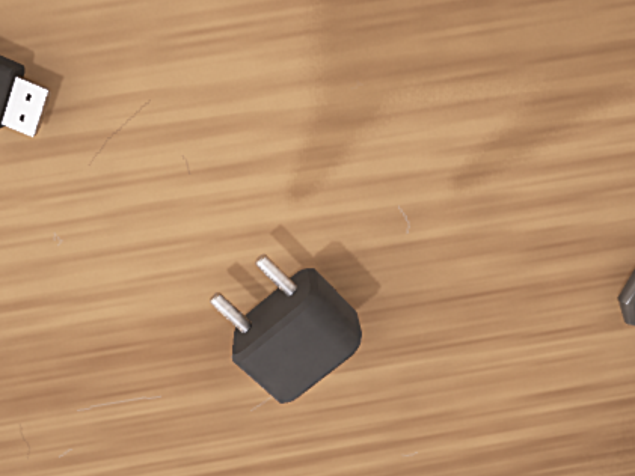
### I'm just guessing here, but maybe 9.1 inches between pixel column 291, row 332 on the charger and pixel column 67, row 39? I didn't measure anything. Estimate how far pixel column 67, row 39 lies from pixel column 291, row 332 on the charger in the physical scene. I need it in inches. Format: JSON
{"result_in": 4.1}

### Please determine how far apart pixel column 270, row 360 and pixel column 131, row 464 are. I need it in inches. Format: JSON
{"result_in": 3.3}

